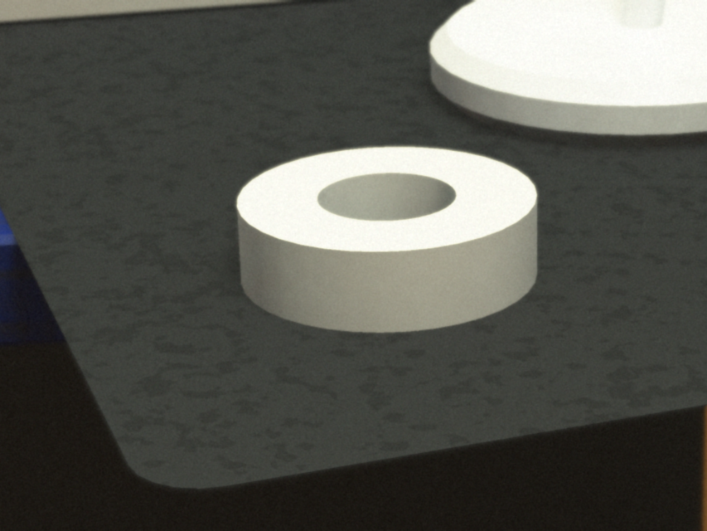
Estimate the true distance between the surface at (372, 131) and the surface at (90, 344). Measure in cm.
Just about 15.2 centimetres.

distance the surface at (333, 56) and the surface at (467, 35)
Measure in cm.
I'd say 6 centimetres.

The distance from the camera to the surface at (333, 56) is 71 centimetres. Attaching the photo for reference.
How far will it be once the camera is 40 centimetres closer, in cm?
It works out to 31 centimetres.

